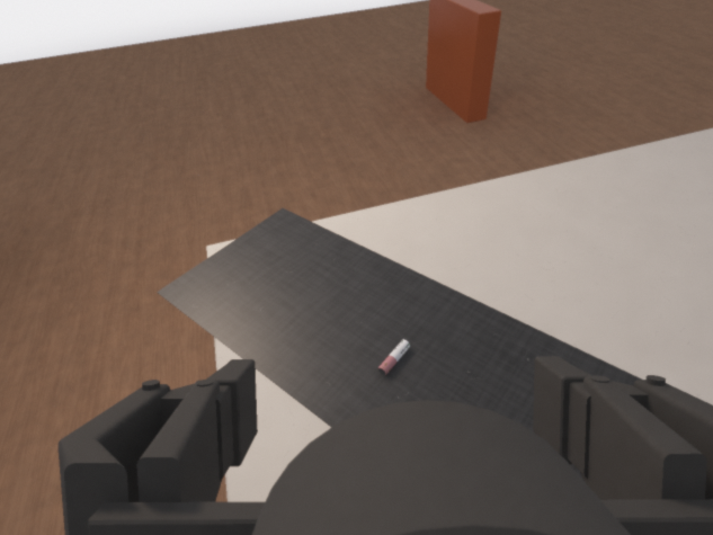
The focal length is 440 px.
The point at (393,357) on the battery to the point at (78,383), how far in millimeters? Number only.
1275

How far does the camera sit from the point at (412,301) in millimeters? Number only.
523

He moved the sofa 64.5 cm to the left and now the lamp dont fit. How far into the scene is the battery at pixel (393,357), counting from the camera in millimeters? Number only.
454

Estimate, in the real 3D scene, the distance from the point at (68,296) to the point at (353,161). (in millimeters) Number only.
1357

